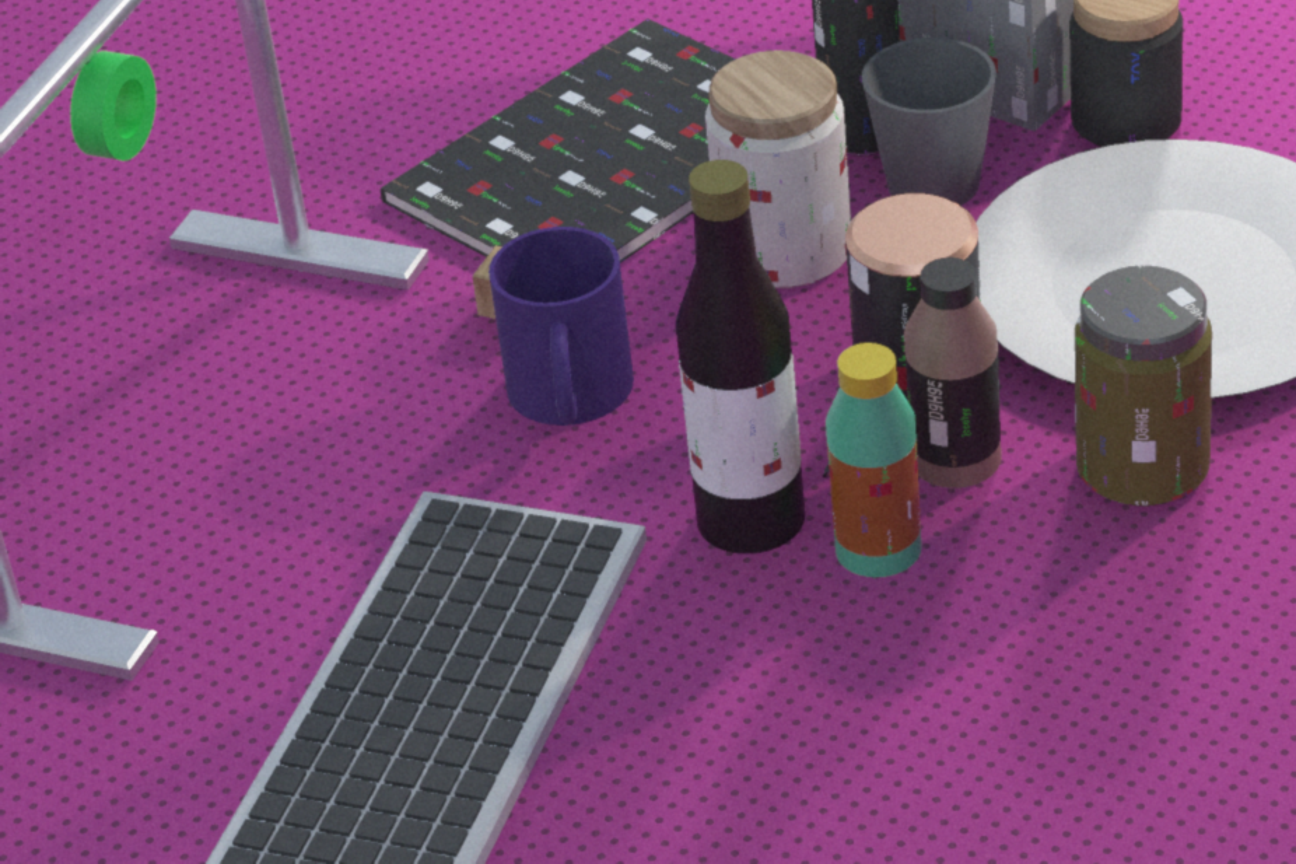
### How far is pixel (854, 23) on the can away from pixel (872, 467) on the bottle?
0.39 metres

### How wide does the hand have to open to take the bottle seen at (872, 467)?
0.05 metres

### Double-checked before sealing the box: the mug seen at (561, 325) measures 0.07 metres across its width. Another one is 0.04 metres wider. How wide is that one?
0.11 metres

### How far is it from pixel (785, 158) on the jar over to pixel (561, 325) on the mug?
0.17 metres

